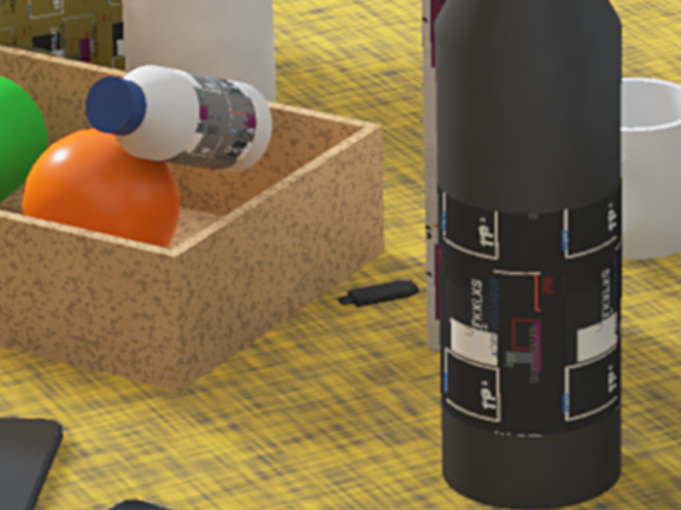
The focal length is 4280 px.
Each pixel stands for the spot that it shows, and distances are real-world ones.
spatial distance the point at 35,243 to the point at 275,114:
0.2 m
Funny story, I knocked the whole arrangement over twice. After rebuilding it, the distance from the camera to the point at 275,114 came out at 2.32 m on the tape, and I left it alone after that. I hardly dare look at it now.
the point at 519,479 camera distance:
2.03 m
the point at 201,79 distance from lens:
2.25 m
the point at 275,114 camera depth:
2.32 m
